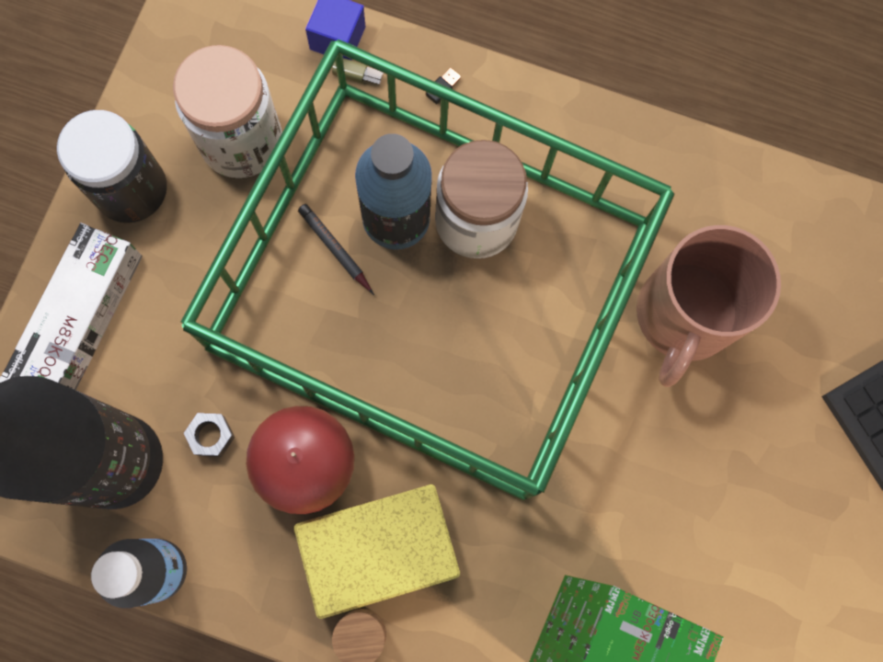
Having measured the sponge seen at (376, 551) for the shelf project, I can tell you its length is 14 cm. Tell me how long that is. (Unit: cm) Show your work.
True span = 14.0 cm (from the question)
No estimate is needed, so the answer is 14.0 cm.
